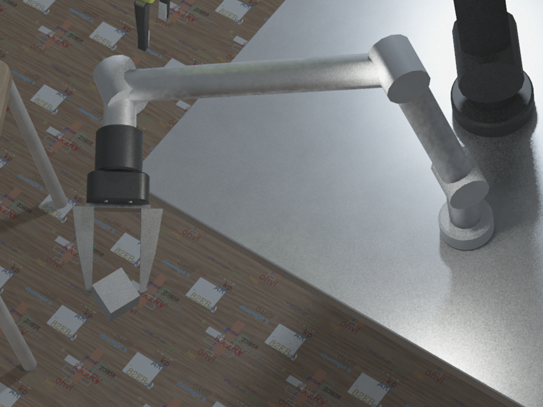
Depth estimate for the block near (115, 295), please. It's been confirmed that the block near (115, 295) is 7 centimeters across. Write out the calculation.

True size = 7.0 cm, as given
Edge pixels: (98, 305), (132, 284)
Size in pixels = sqrt((132 - 98)**2 + (305 - 284)**2) = 40 px
Focal length ~ 1890 px
Distance from the camera = focal length * true size / size in pixels = 1890 * 7.0 / 40 = 330.8 cm
